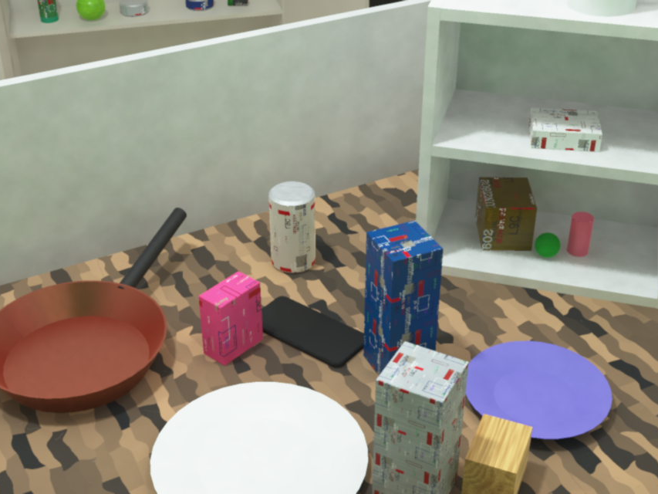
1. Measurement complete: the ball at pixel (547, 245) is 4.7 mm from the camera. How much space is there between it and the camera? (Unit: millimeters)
4.7 mm can't be right. It looks like about 1417 mm.
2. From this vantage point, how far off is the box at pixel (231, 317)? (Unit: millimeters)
~1232 mm
